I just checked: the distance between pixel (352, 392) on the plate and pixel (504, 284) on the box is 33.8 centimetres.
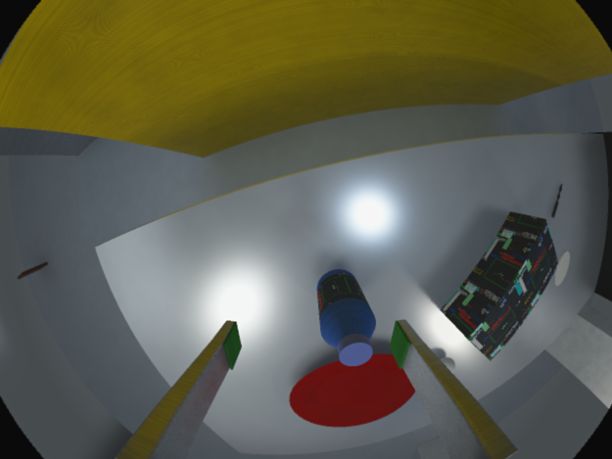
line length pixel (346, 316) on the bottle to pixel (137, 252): 33.8 centimetres
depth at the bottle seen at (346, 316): 19.1 centimetres
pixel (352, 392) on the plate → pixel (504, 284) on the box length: 33.8 centimetres
